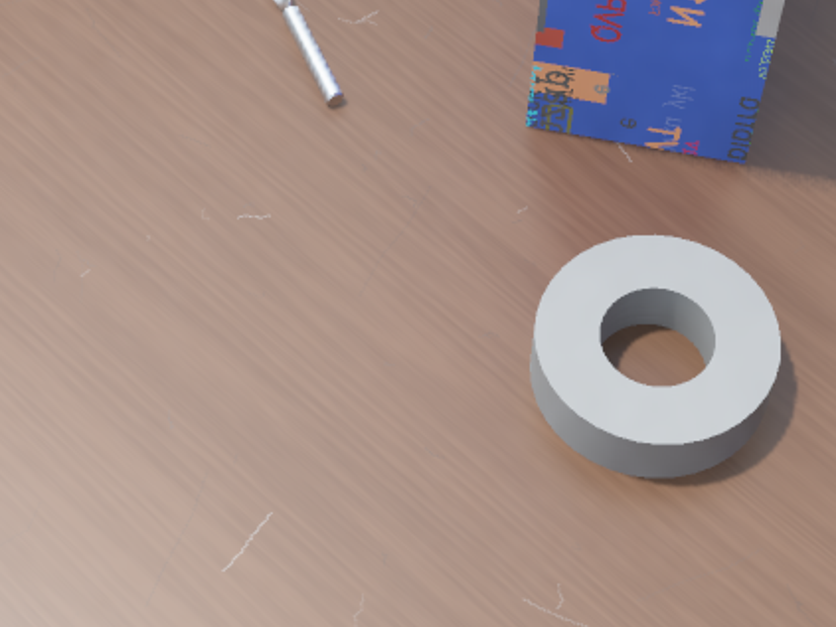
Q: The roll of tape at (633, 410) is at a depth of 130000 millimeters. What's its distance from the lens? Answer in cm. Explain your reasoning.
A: 130000 millimeters can't be right, so I'll go by the picture.
True span ≈ 6.6 cm
Edges: (537, 327), (771, 385)
Apparent span = √((771 − 537)² + (385 − 327)²) = 241 px
Focal length ≈ 2490 px
Distance = focal length × true span / apparent span = 2490 × 6.6 / 241 = 68.2 cm
